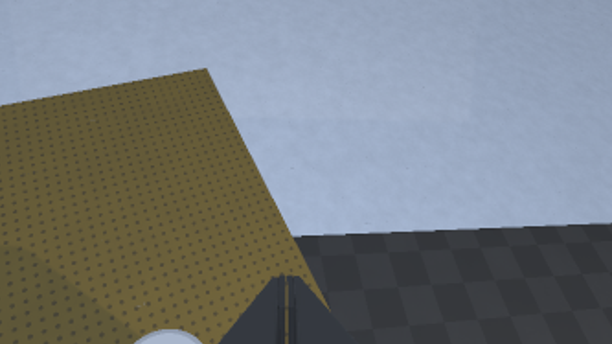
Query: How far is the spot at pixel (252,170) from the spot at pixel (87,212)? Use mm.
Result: 195 mm
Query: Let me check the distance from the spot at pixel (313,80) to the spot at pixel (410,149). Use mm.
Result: 558 mm
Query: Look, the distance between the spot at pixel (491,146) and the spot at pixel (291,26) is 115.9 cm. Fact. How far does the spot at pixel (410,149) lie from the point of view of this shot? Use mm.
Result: 1963 mm
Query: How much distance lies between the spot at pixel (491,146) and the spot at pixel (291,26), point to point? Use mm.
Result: 1159 mm
